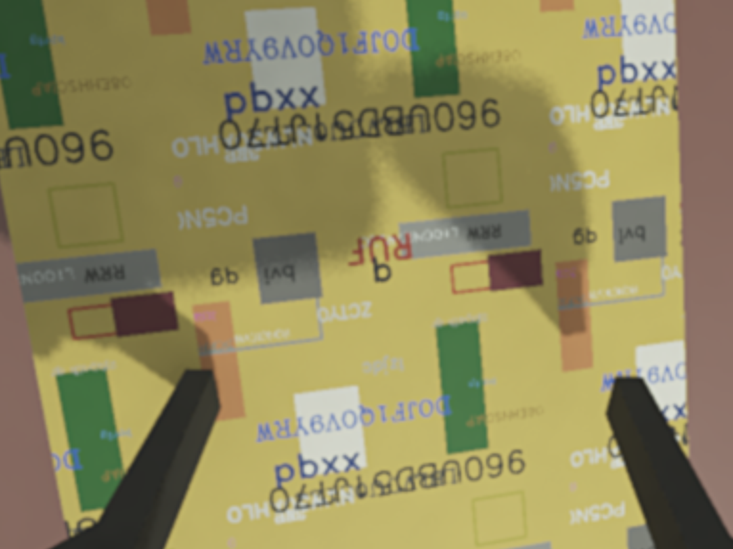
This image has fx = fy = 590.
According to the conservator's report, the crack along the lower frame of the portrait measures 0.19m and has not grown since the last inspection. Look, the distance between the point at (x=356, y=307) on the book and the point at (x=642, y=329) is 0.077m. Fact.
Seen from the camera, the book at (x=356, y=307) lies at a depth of 0.147m.
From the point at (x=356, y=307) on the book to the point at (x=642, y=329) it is 0.077m.
